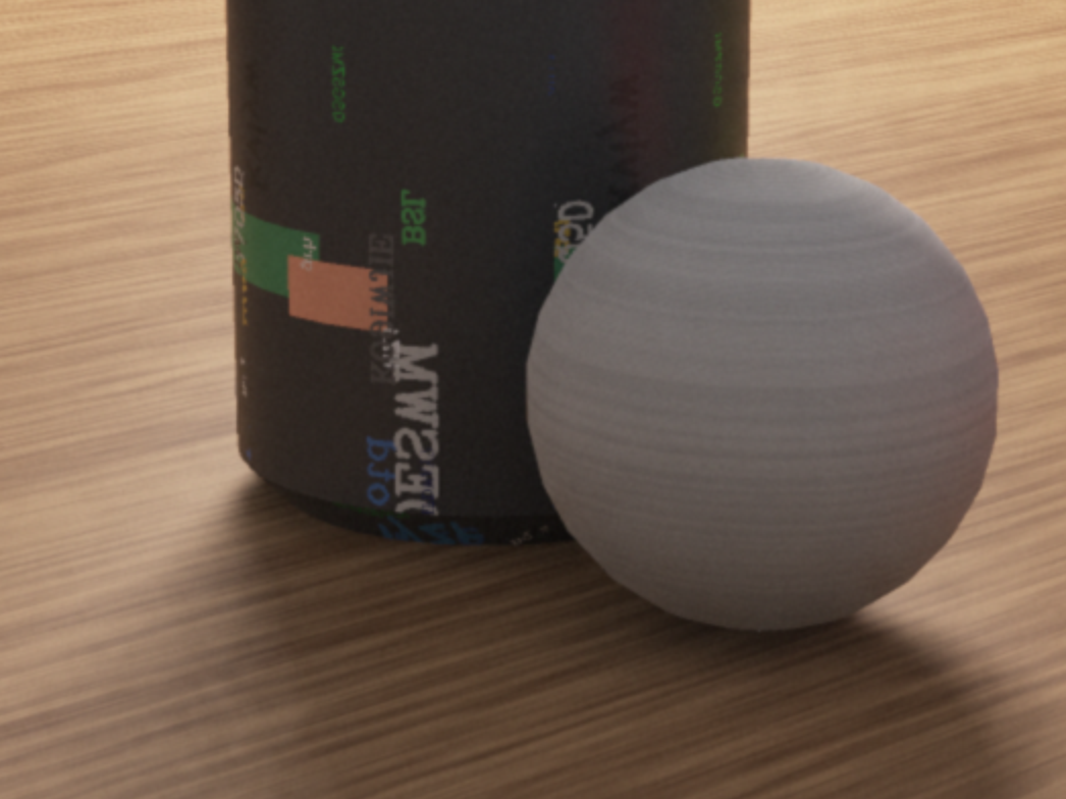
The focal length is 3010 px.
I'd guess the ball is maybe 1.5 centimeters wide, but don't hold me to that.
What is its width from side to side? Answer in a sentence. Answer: The span of the ball from edge to edge is 5.5 centimeters.
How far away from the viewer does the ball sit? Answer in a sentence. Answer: The z-distance from the camera to the ball is 33.4 centimeters.
